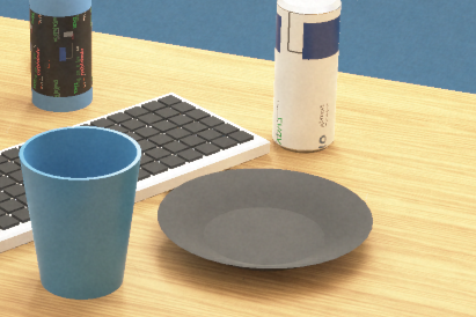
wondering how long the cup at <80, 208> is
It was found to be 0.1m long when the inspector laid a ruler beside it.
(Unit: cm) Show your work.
True size = 10.0 cm (from the question)
Answer: 10.0 cm
